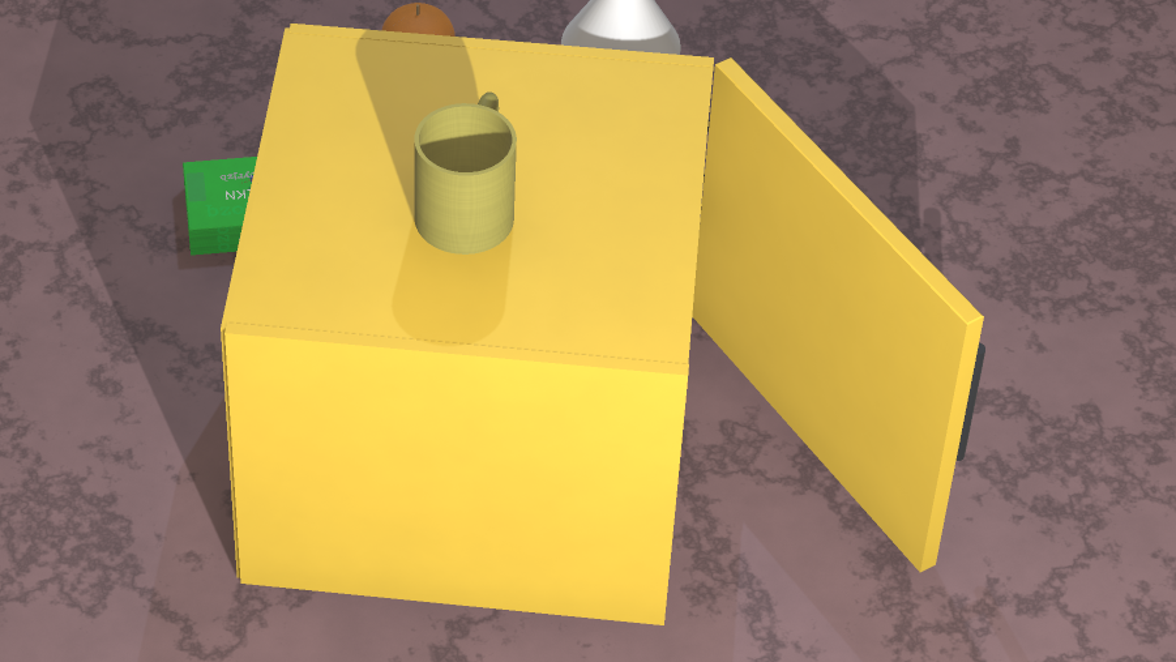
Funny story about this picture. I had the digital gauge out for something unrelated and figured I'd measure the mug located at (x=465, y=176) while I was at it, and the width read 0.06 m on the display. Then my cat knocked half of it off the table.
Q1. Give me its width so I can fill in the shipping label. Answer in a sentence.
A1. The stated value is 0.06 m.

